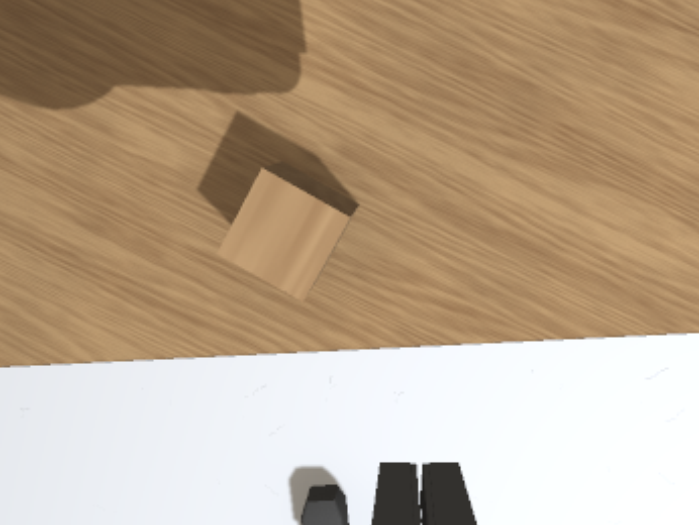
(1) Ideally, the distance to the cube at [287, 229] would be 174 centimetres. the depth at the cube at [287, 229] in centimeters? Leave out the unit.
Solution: 24
